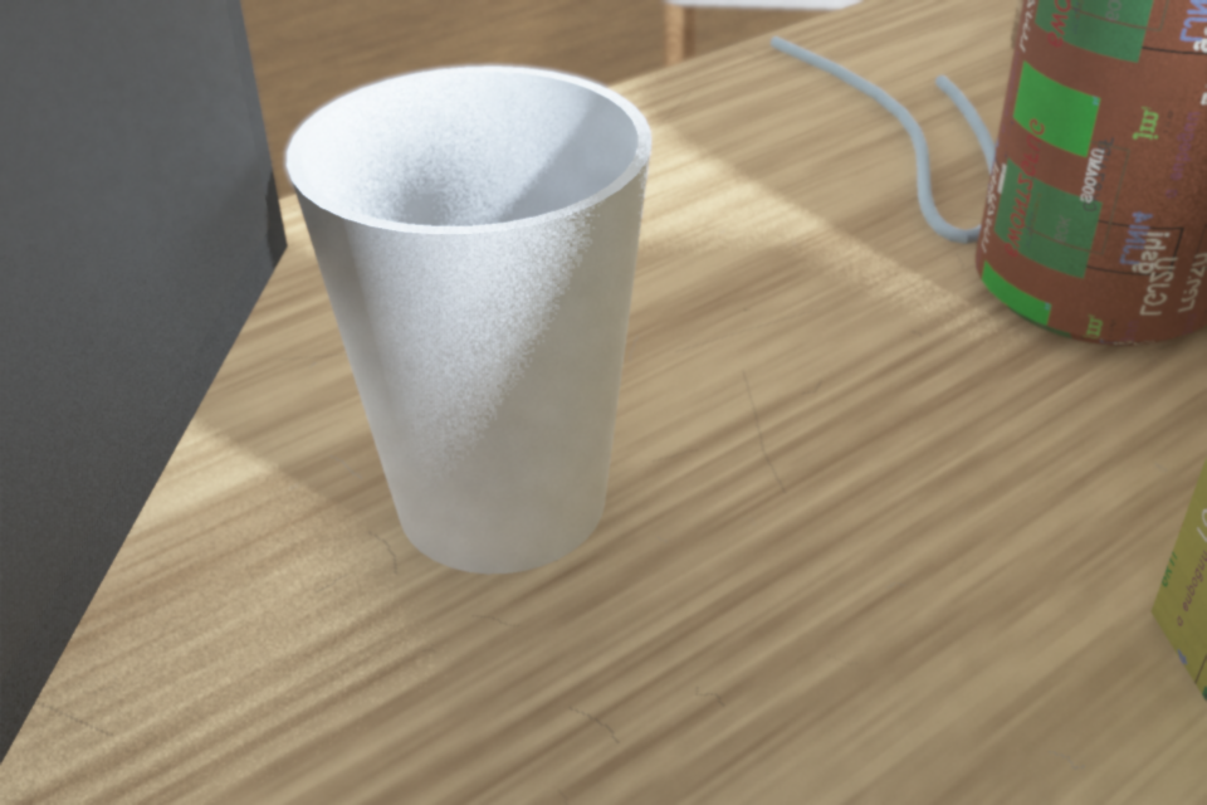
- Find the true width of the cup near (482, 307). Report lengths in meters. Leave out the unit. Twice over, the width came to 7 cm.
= 0.07
